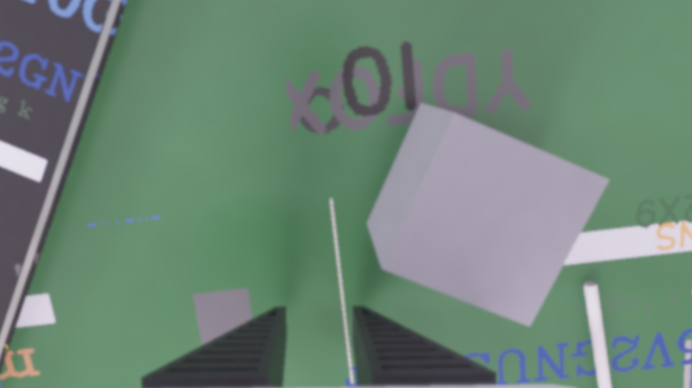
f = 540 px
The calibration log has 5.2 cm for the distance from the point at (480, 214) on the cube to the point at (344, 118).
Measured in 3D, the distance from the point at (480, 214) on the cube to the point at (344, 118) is 5.2 cm.
